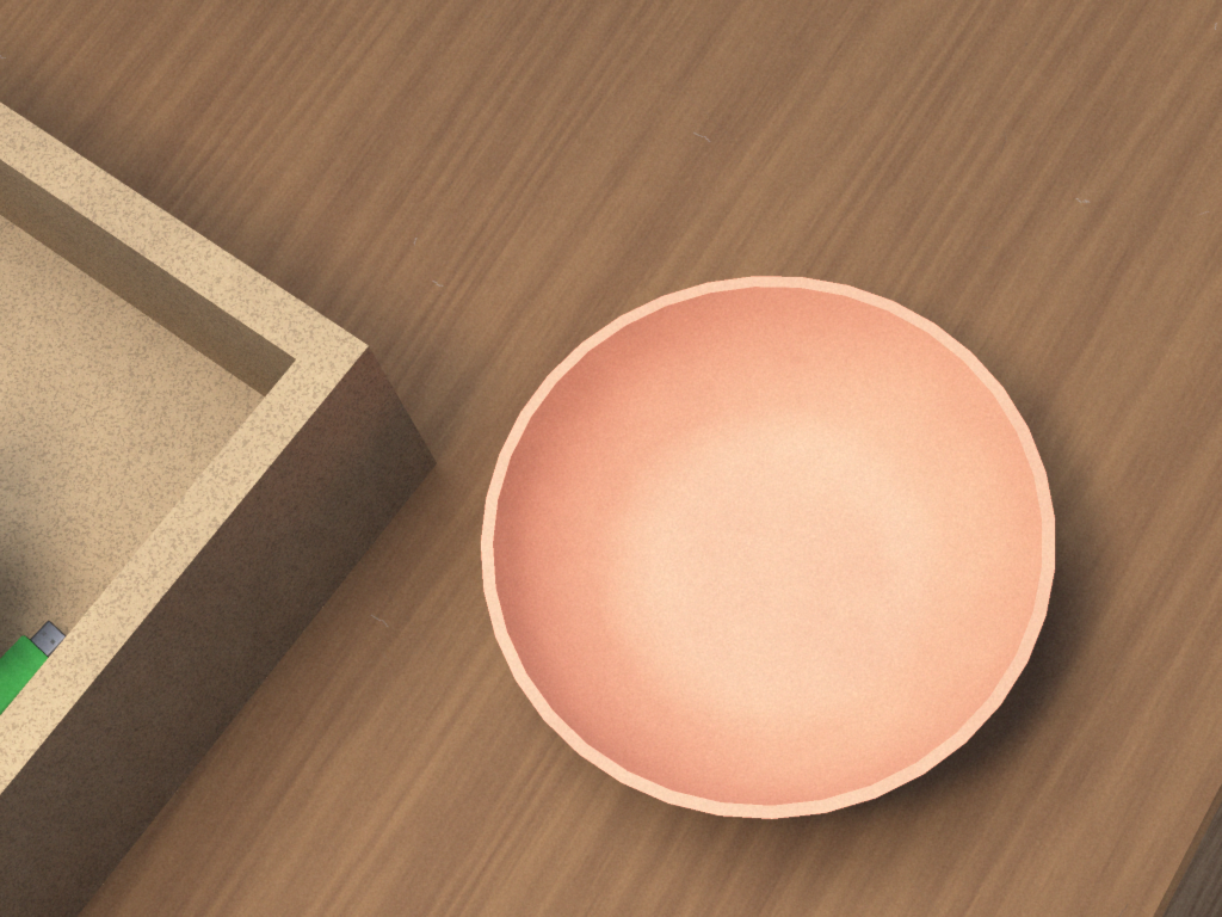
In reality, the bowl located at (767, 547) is 0.14 m wide.
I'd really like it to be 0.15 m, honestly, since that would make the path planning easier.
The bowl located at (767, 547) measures 0.14 m across.
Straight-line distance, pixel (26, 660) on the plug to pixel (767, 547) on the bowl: 0.2 m.
